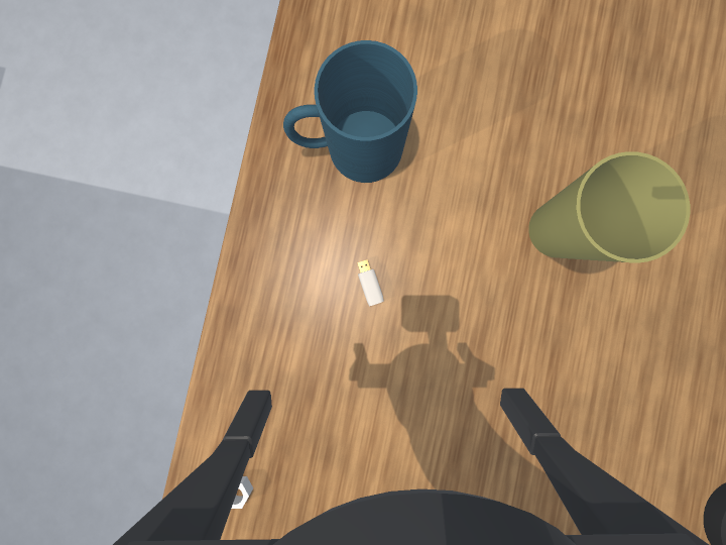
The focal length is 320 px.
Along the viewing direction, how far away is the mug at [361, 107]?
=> 353 mm
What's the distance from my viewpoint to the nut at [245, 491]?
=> 333 mm
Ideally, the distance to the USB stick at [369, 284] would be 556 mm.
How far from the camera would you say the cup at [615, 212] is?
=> 312 mm
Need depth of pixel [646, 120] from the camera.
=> 359 mm
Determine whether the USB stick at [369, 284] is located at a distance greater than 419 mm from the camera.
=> No
